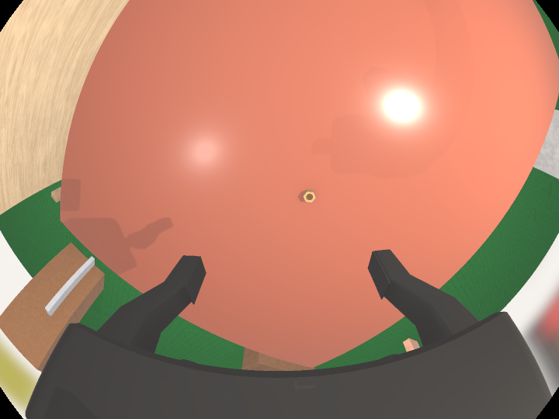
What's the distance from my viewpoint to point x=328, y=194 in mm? 244 mm
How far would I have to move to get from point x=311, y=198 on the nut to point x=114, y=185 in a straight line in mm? 289 mm
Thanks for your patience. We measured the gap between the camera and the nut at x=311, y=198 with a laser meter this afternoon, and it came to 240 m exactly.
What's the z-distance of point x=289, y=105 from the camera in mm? 201 mm
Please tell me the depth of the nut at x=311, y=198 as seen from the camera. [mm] It looks closer to 242 mm, so I'd double-check that 240 m.
